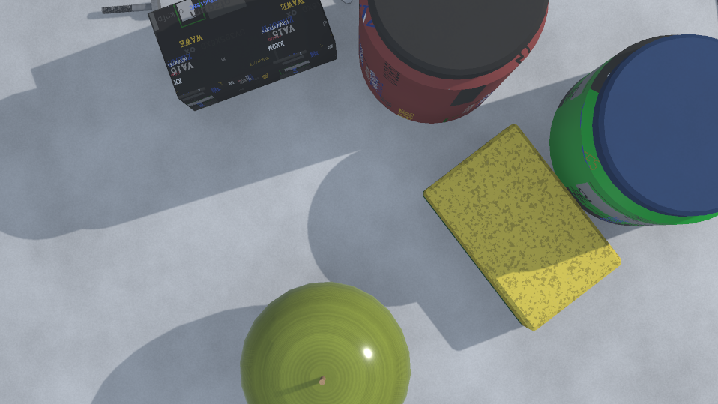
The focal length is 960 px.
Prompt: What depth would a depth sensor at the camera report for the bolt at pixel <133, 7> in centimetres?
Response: 51.6 centimeters

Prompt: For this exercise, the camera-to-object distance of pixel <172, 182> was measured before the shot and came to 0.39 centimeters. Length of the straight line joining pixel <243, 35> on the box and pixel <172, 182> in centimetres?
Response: 9.6 centimeters

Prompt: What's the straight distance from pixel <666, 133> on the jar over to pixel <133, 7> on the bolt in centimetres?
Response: 28.3 centimeters

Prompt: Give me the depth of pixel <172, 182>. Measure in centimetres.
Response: 0.39 centimeters can't be right. It looks like about 52 centimeters.

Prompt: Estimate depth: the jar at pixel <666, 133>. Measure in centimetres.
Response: 42.3 centimeters

